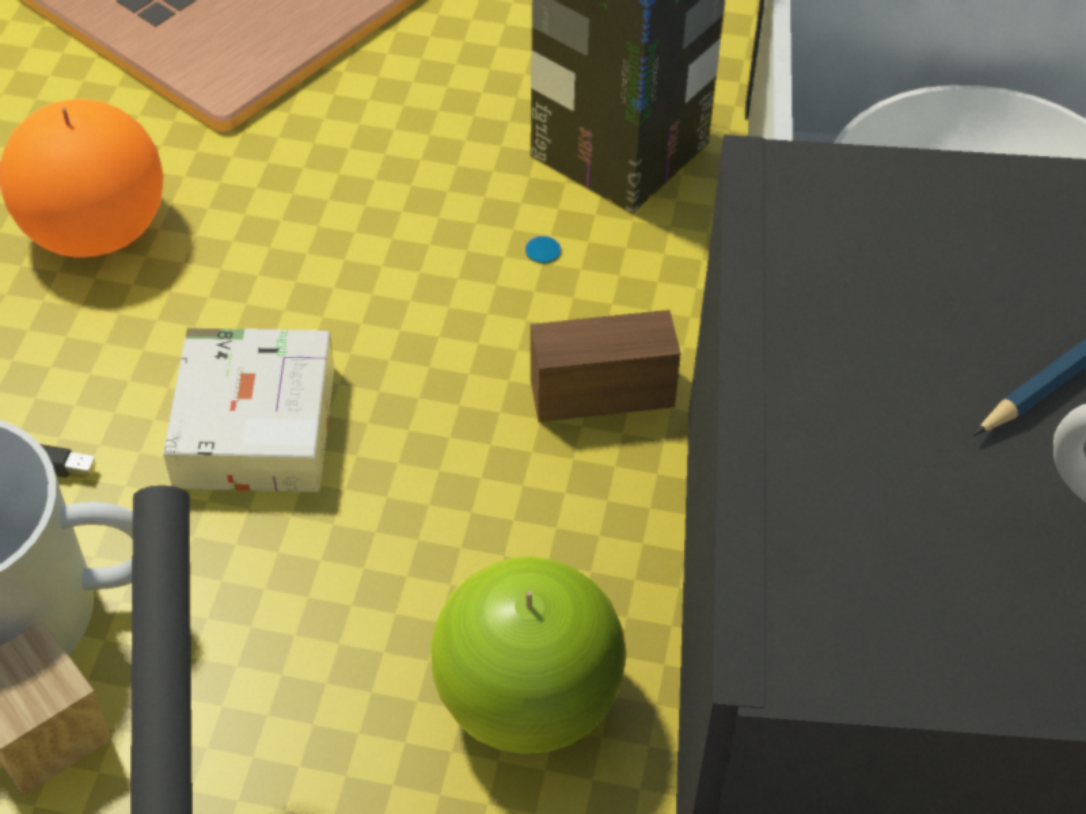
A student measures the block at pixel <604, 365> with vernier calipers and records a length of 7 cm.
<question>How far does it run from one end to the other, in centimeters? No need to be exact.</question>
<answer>7 cm</answer>
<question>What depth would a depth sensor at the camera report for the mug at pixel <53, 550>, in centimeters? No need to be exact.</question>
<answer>71 cm</answer>
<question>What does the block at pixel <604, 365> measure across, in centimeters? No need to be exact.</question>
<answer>5 cm</answer>
